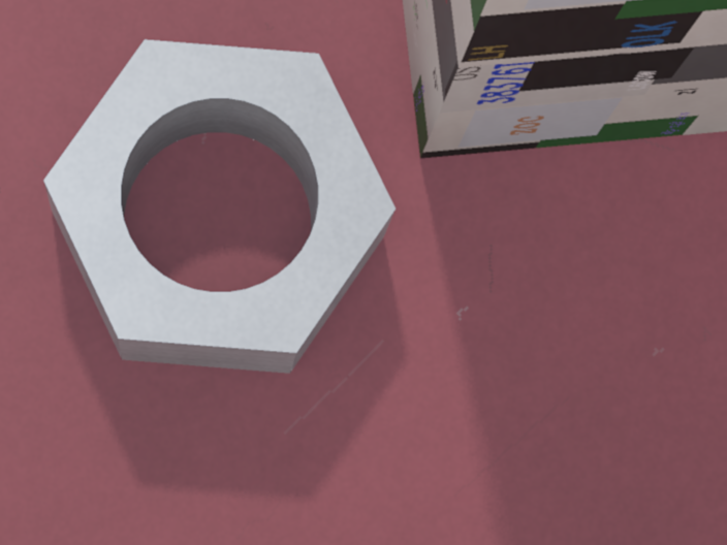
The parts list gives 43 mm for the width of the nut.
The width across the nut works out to 43 mm.
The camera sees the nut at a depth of 346 mm.
